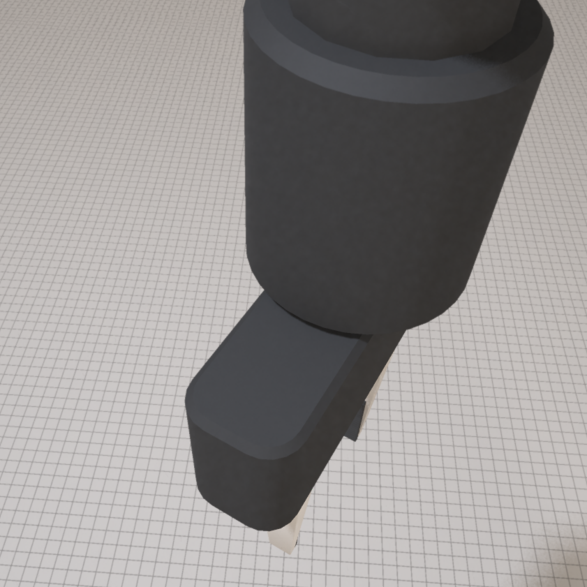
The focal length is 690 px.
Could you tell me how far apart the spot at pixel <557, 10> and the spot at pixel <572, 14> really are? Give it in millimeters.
roughly 59 mm

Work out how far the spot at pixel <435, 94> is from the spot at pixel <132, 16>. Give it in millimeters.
roughly 2744 mm

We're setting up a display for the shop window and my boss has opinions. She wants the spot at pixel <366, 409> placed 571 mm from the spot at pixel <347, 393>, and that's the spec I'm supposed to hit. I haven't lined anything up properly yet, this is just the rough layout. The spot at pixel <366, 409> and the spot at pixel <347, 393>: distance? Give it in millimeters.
roughly 118 mm

